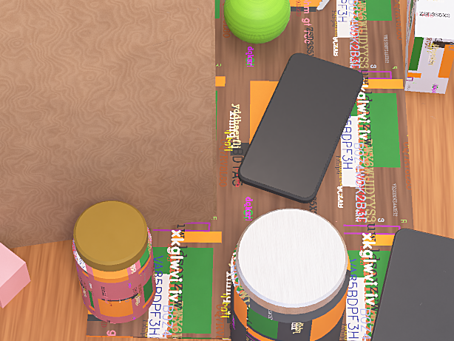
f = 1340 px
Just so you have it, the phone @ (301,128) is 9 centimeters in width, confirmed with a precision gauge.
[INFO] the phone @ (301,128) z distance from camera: 150 centimeters
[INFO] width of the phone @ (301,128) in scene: 9 centimeters
